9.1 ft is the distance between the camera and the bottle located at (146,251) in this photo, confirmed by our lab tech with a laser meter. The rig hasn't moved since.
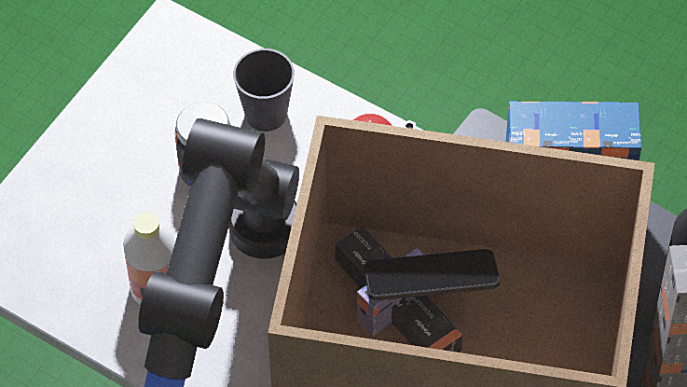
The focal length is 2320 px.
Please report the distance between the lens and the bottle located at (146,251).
9.1 ft.
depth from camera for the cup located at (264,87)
Approx. 9.9 ft.
